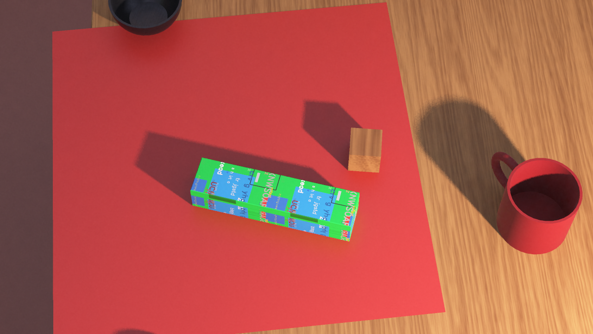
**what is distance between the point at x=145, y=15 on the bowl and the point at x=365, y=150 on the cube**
1.1 ft

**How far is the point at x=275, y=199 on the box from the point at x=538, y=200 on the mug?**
1 ft

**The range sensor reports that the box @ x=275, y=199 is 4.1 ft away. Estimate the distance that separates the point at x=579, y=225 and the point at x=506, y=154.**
0.4 ft

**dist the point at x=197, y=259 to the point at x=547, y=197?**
1.3 ft

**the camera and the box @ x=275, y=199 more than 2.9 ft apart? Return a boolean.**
True

